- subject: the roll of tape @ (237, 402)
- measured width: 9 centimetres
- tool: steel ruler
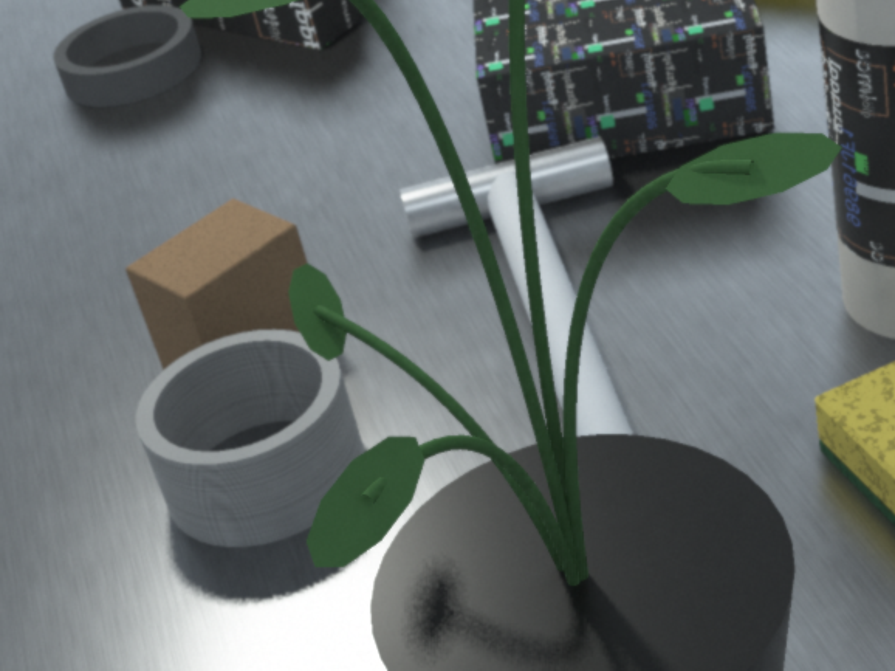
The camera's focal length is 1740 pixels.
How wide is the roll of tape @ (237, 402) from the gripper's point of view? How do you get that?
Actual span ≈ 9.0 cm (as stated)
So the width is 9.0 cm.
